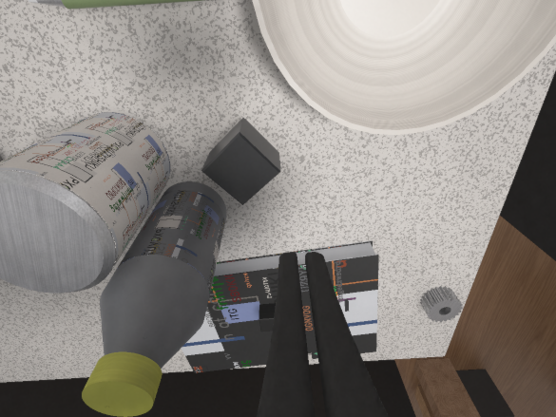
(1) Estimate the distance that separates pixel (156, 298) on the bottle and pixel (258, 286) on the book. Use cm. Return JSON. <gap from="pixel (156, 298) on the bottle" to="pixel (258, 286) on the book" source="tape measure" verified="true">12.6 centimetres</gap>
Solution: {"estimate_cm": 12.6}
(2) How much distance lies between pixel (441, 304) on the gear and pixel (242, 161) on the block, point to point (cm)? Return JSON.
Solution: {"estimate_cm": 22.4}
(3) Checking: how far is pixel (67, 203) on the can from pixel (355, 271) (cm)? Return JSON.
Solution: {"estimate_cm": 20.1}
